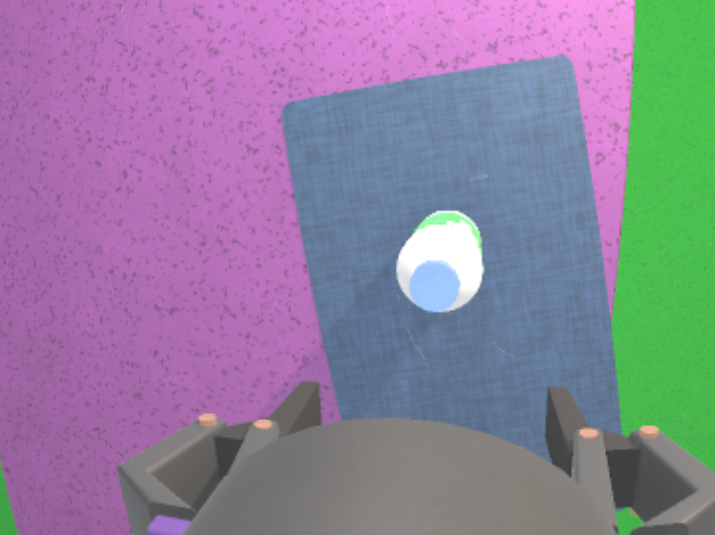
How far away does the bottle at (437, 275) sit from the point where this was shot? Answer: 0.359 meters.
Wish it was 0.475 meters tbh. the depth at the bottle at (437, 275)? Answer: 0.359 meters.
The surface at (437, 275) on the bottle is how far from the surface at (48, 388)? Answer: 0.528 meters.
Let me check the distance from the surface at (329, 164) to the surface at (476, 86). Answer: 0.147 meters.
